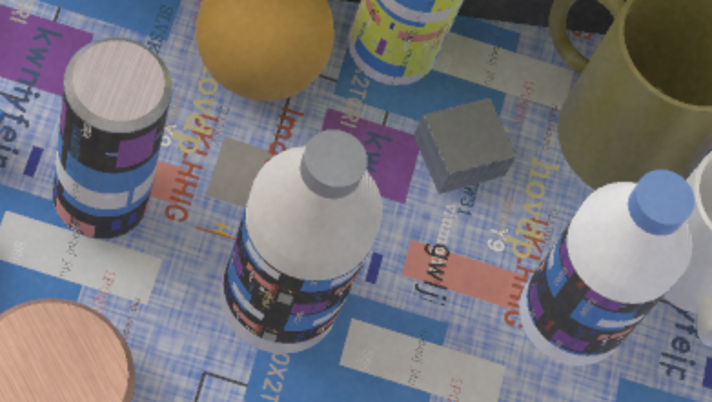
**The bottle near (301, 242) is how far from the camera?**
88.9 centimetres

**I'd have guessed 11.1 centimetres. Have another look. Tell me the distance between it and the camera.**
88.9 centimetres

